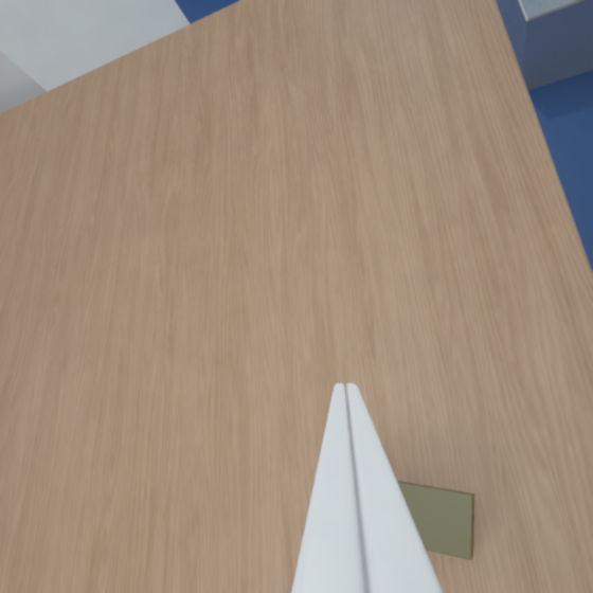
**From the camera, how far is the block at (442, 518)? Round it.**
~32cm

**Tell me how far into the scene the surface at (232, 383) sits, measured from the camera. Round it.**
~46cm

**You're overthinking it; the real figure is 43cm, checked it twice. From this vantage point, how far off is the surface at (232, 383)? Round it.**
43cm

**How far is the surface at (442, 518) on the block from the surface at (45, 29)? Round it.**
~111cm

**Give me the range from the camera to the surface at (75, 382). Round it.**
~51cm

